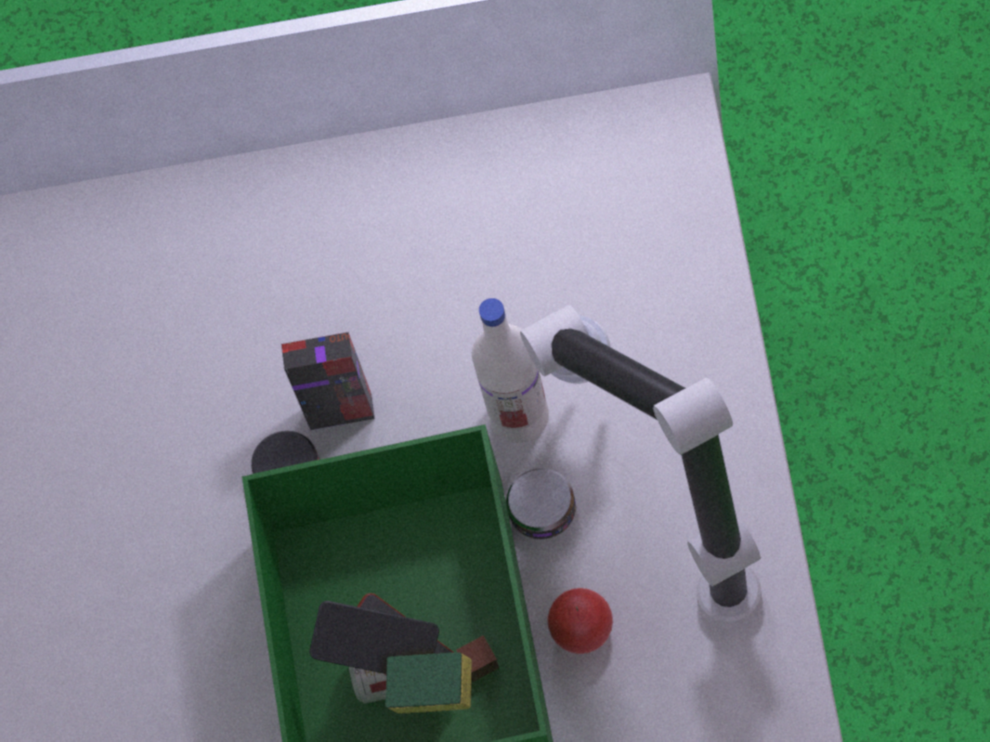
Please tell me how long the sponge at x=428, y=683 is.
Approximately 0.1 meters.
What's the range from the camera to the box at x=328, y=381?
3.44 meters from the camera.
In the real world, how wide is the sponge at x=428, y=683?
That'd be about 0.06 meters.
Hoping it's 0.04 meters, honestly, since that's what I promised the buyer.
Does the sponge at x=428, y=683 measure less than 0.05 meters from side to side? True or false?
false
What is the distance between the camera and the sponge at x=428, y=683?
Roughly 3.23 meters.
